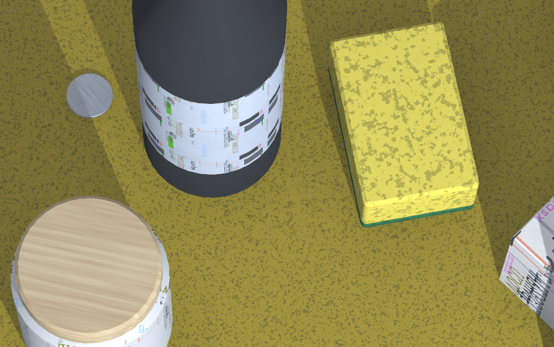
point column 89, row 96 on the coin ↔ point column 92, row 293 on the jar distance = 0.18 metres
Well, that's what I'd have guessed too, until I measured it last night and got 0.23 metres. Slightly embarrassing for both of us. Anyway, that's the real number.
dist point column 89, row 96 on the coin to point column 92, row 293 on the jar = 0.23 metres
